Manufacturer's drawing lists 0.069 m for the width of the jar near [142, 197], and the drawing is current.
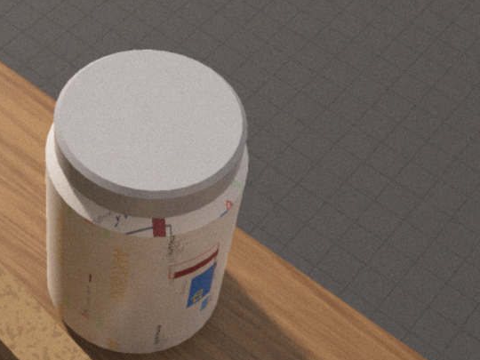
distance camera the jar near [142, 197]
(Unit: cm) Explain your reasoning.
True size ≈ 6.9 cm (from the question)
Edge pixels: (46, 201), (240, 201)
Apparent size = 240 − 46 = 194 px
Focal length ≈ 1080 px
Depth = focal length × true size ÷ apparent size = 1080 × 6.9 ÷ 194 = 38.4 cm
